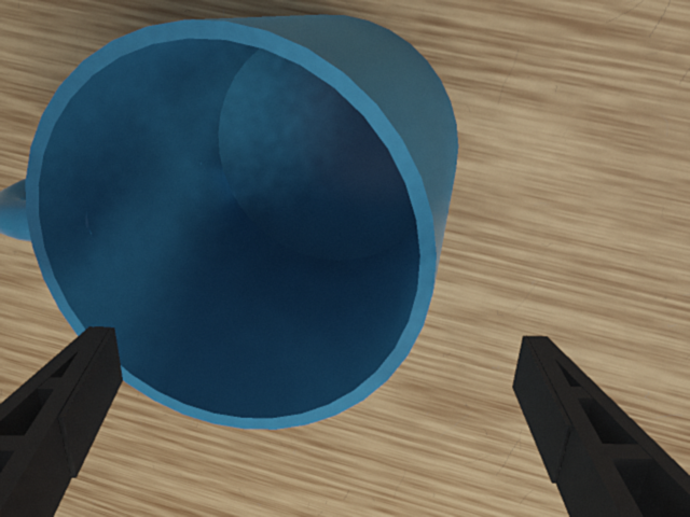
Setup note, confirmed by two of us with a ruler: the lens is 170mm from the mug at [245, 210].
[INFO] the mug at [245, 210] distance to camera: 170mm.
